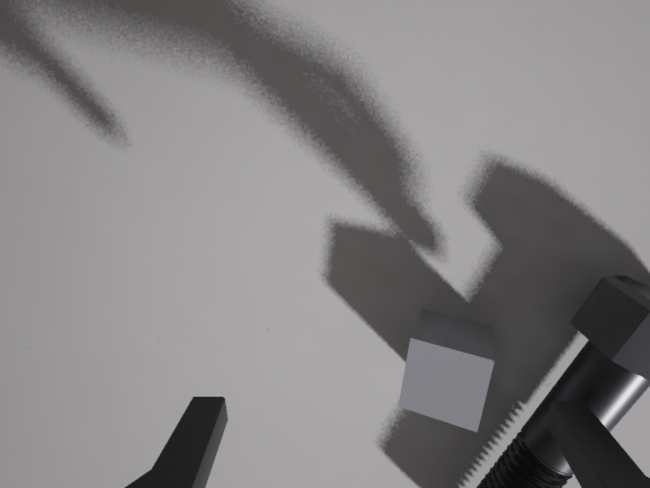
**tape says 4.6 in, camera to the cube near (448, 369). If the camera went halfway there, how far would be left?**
2.3 in

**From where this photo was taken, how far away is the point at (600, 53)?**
4.2 in

